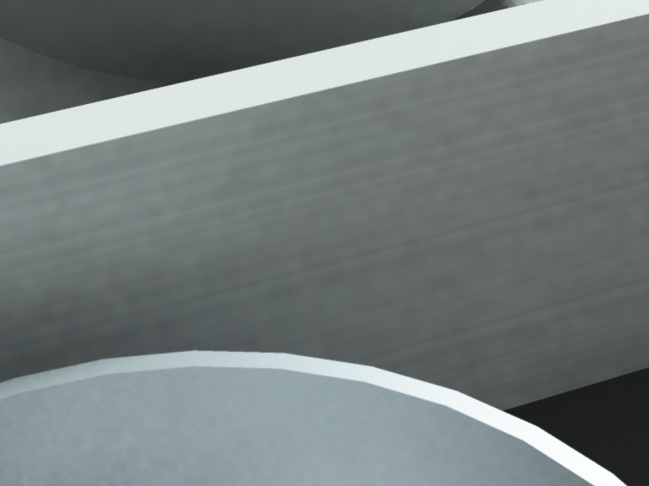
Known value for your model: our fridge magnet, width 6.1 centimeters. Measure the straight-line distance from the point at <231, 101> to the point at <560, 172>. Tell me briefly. Straight line: 5.7 centimeters.
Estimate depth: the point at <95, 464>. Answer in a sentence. The point at <95, 464> sits about 25 centimeters away.
